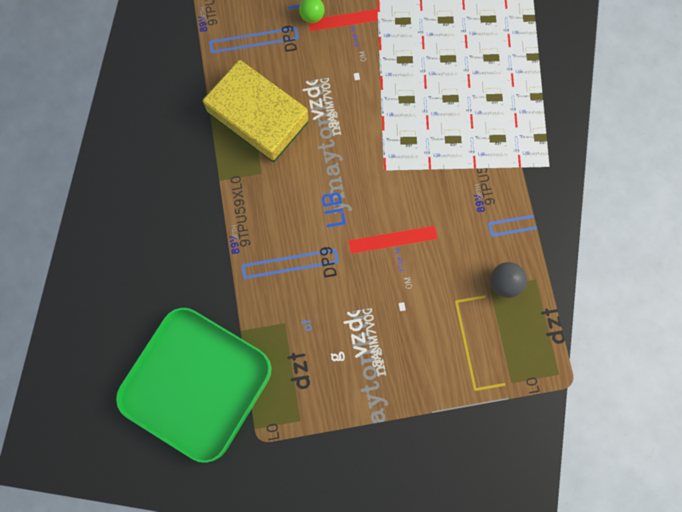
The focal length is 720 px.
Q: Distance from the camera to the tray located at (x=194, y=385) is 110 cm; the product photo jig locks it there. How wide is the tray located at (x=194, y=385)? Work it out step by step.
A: Depth = 110.0 cm (from the question)
Edges: (142, 352), (246, 417)
Size in pixels = sqrt((246 - 142)**2 + (417 - 352)**2) = 123 px
Real size = depth * size in pixels / focal length = 110.0 * 123 / 720 = 18.8 cm
